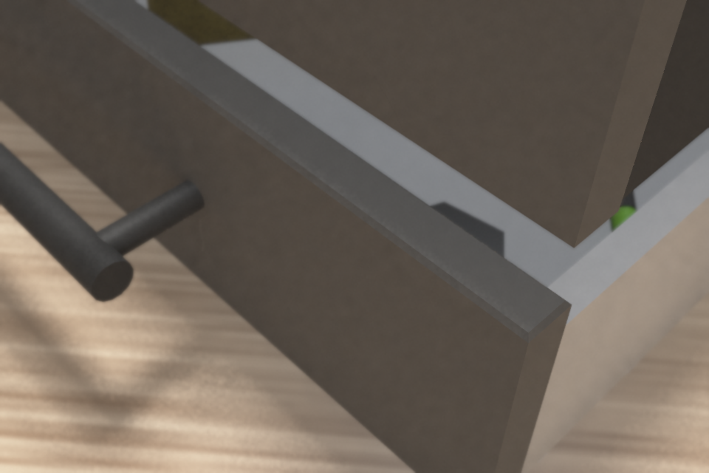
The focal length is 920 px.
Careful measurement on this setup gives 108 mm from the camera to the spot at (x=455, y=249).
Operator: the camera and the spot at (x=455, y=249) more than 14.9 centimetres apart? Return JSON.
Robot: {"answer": false}
